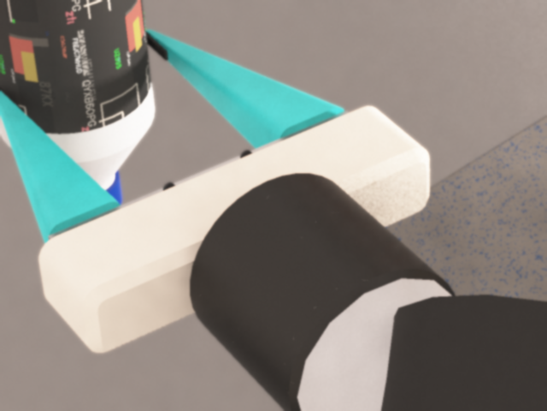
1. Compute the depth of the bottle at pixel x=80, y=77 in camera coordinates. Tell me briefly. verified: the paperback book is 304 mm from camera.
Seen from the camera, the bottle at pixel x=80, y=77 lies at a depth of 865 mm.
